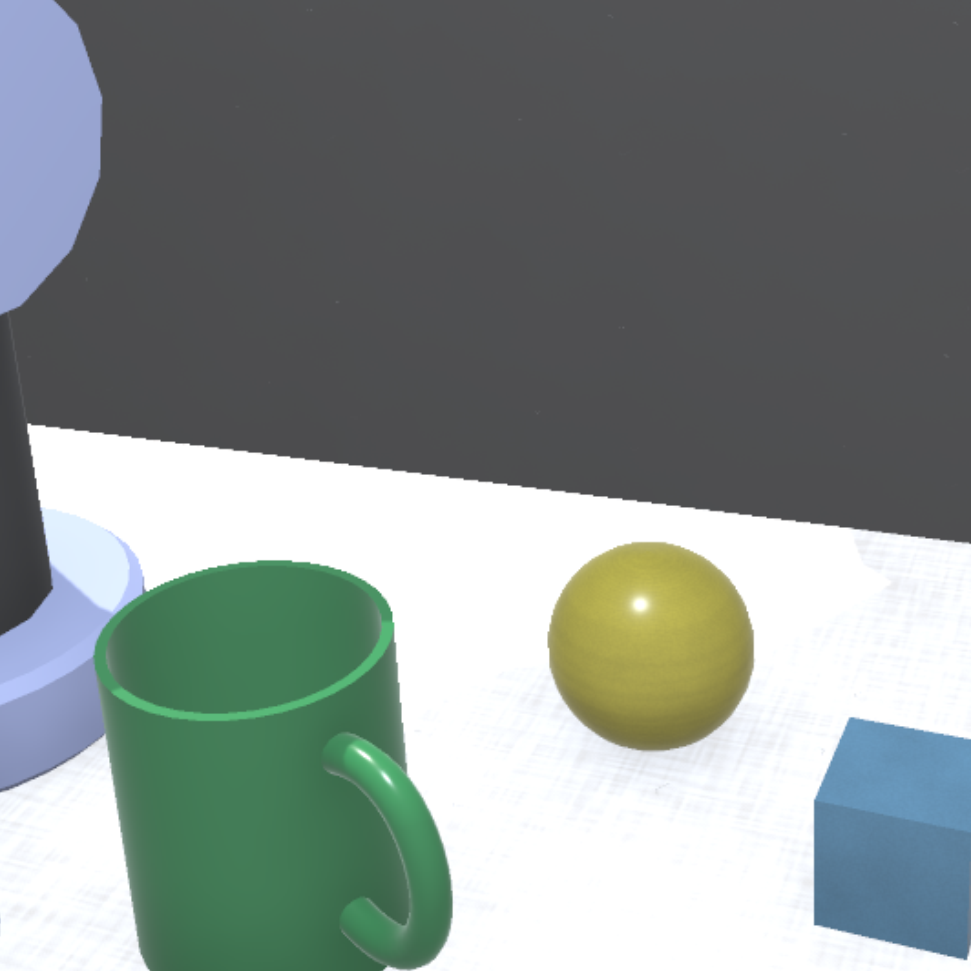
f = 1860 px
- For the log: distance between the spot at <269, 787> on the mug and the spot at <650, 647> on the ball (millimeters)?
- ~128 mm
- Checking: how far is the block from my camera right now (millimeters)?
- ~449 mm
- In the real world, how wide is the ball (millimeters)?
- ~57 mm
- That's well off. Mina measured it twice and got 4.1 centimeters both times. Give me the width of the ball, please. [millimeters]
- 41 mm
